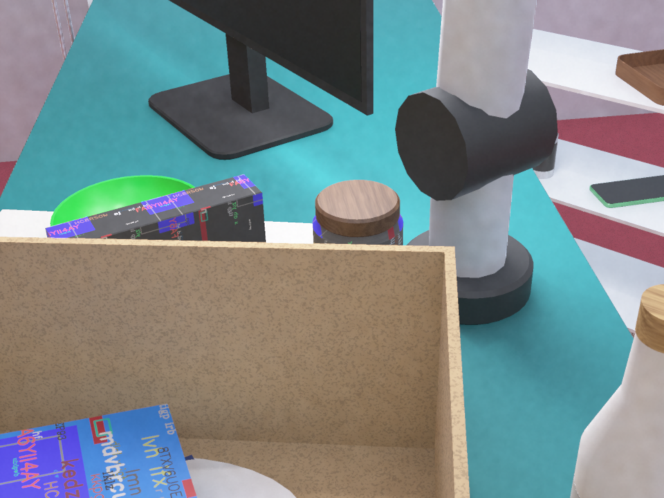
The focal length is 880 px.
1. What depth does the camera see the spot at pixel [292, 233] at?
The spot at pixel [292, 233] sits about 881 mm away.
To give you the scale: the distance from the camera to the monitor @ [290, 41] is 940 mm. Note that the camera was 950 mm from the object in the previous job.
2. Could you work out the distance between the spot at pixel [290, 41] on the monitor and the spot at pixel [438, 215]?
It comes to 313 mm.
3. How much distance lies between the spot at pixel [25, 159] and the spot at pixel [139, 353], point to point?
It comes to 523 mm.
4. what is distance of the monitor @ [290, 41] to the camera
940 mm.
